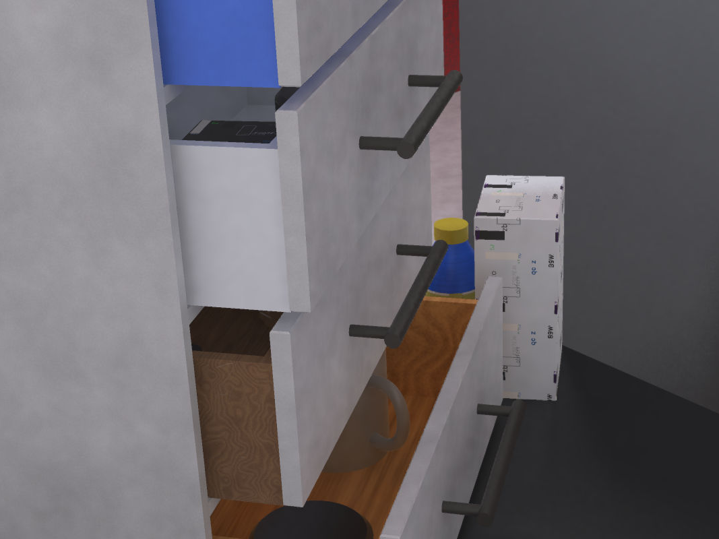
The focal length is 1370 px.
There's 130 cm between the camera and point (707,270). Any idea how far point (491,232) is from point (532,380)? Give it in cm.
12.5
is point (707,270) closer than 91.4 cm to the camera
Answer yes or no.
no
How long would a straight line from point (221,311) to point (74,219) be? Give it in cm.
28
